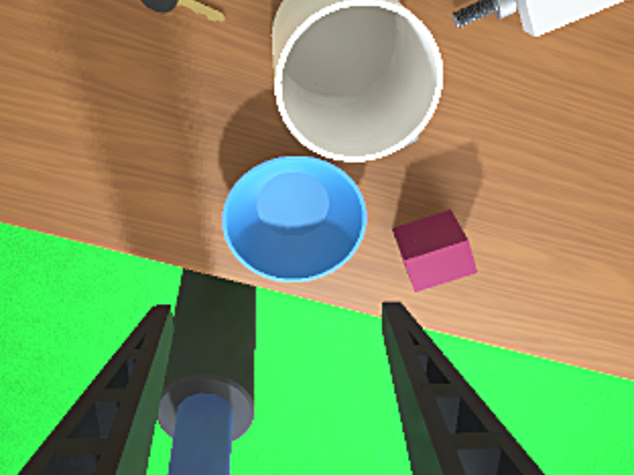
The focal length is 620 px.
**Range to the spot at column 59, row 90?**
Around 42.8 cm.

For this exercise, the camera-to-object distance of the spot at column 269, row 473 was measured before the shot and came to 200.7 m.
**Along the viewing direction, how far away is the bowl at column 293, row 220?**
Around 49.4 cm.

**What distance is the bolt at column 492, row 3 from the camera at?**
Around 40.7 cm.

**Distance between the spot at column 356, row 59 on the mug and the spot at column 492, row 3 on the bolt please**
Around 9.7 cm.

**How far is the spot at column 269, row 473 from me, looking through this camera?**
I think there's been a mix-up: it looks like 200.7 cm, not 200.7 m.

